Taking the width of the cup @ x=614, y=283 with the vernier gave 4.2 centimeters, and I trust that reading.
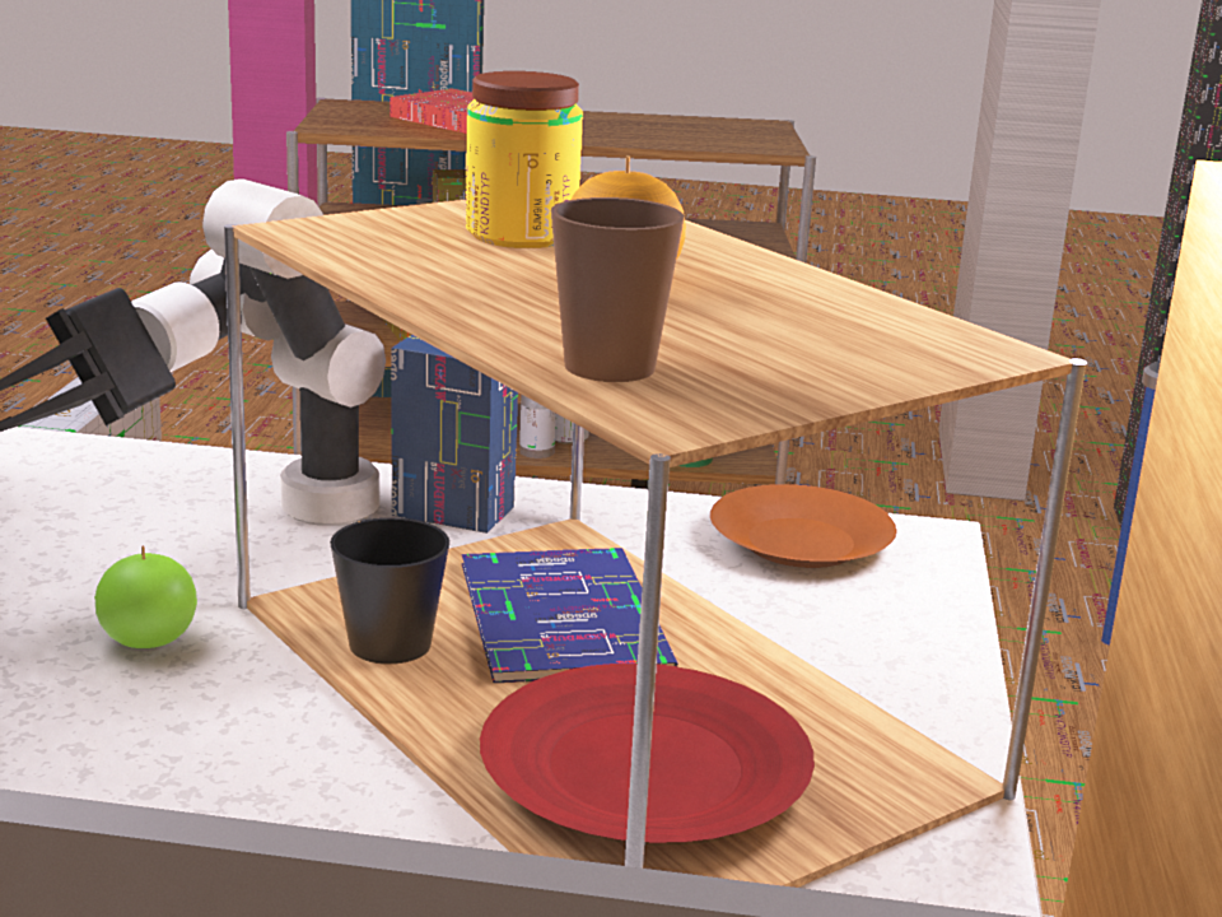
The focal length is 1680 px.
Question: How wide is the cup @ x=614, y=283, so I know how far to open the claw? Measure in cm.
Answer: 4.2cm

